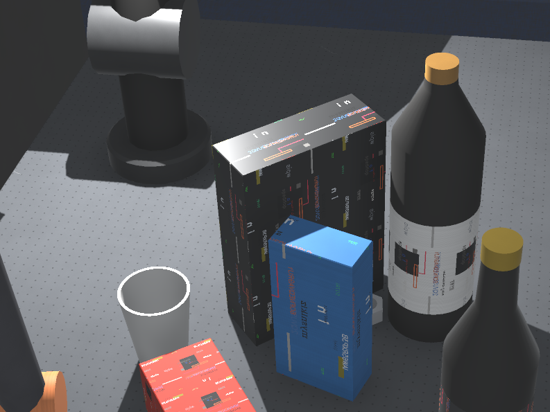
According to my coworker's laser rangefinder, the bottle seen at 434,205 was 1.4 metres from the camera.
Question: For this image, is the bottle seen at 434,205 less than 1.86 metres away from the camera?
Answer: yes

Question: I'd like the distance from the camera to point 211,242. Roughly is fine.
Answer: 1.74 metres

